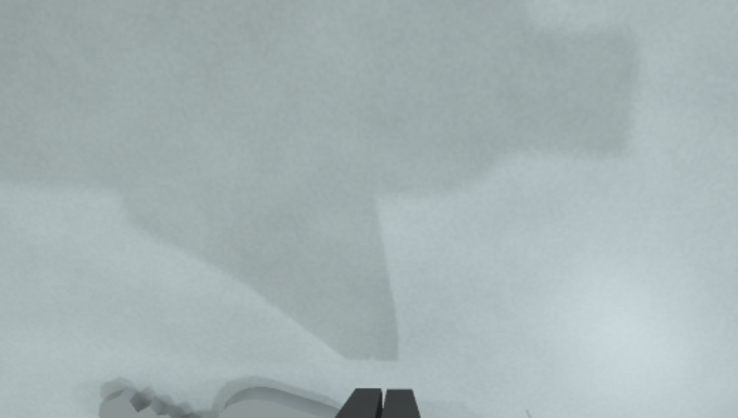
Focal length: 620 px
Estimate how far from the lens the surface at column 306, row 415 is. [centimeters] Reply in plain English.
The surface at column 306, row 415 has a depth from the camera of 10.6 cm.
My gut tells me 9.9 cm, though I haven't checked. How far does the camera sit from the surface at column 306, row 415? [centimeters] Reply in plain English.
The distance between the lens and the surface at column 306, row 415 is 10.6 cm.
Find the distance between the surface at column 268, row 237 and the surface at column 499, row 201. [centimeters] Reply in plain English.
Between the surface at column 268, row 237 and the surface at column 499, row 201, the distance is 3.6 cm.
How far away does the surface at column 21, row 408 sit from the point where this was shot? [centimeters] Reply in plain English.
Seen from the camera, the surface at column 21, row 408 lies at a depth of 11.9 cm.
